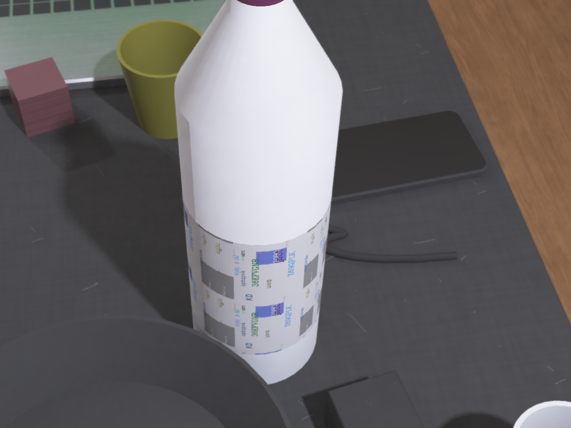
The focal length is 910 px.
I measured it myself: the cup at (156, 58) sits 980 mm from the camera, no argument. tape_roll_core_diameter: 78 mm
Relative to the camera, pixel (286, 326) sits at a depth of 729 mm.
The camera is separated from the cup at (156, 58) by 980 mm.
